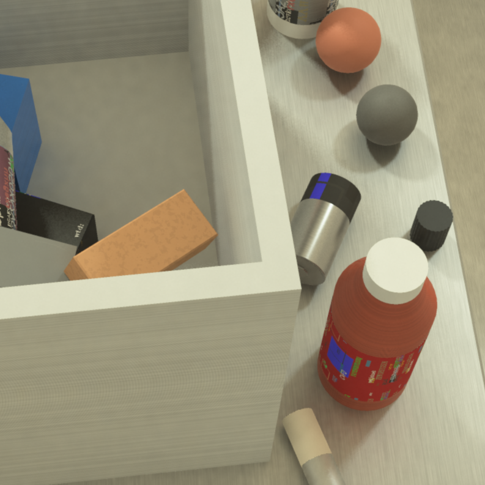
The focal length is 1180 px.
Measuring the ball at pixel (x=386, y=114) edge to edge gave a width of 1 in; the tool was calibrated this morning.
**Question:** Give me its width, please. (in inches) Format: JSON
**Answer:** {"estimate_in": 1}

